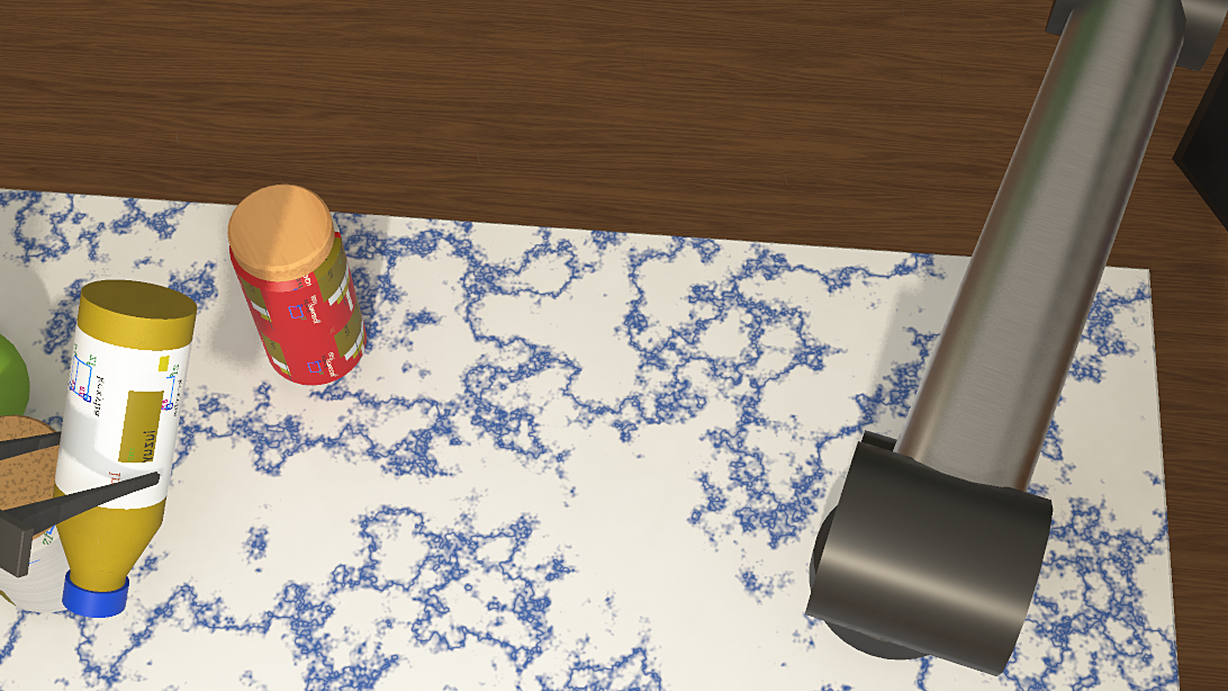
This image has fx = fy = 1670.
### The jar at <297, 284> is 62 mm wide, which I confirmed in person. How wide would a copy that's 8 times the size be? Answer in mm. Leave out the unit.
496

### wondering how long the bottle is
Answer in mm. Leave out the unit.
162

